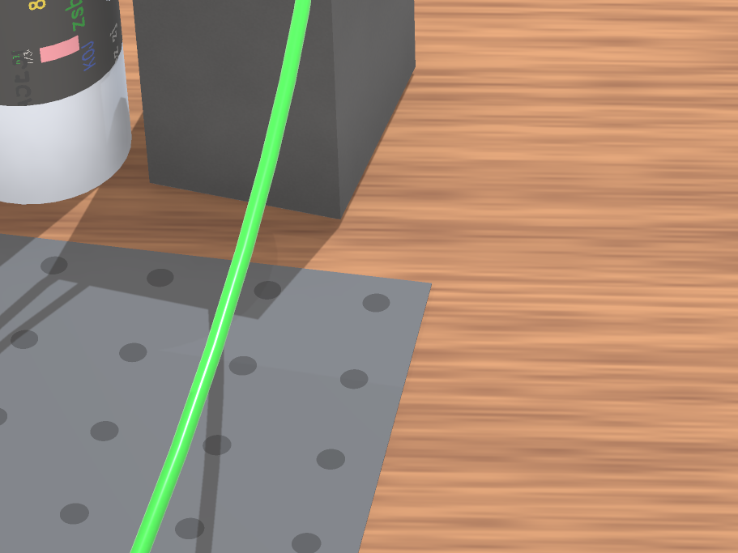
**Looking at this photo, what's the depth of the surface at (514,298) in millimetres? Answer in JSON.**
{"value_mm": 994}

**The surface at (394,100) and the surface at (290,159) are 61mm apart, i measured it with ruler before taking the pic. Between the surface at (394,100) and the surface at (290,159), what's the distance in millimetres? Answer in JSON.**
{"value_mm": 61}

